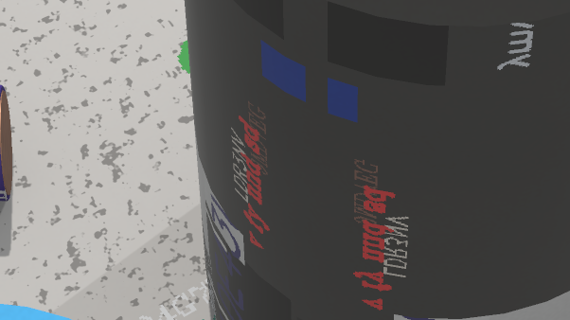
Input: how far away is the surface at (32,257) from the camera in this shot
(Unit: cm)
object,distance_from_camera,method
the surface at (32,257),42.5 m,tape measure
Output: That 42.5 m doesn't fit this picture. I'd estimate 42.5 cm.
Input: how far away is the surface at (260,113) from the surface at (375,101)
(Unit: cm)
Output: 2.4 cm
